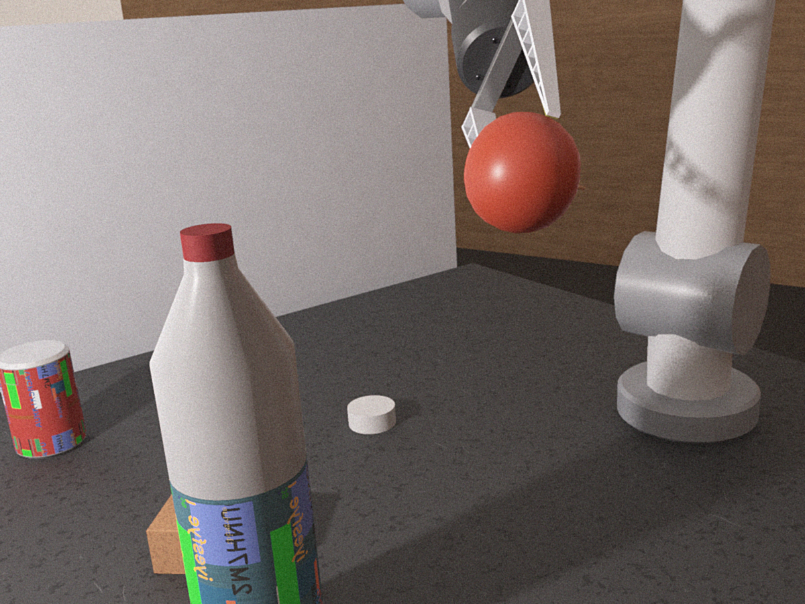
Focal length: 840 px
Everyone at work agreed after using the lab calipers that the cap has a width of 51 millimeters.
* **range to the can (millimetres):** 878
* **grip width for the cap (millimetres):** 51
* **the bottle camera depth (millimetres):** 494
